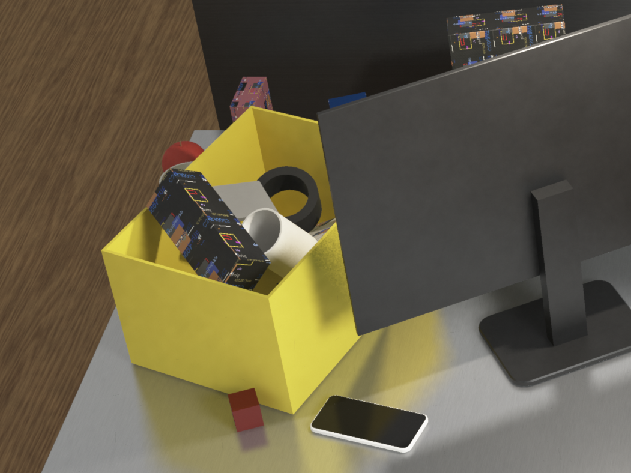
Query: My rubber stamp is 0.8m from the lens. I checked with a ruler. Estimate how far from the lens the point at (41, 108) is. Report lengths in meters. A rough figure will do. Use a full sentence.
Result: The point at (41, 108) sits 5.7m from the camera.
